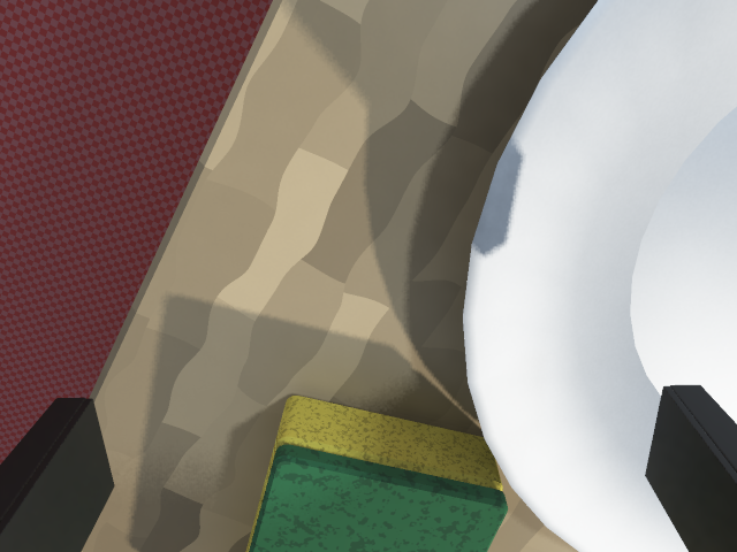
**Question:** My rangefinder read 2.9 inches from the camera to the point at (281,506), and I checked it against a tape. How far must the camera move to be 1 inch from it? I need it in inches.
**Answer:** It works out to 1.9 inches.

